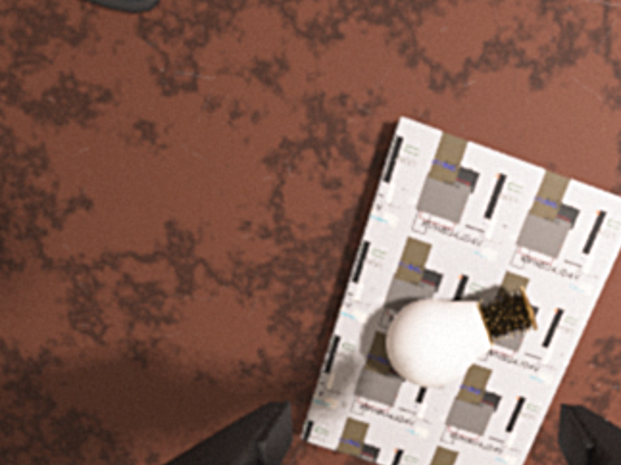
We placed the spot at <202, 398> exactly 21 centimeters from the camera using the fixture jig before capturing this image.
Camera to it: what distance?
21 centimeters
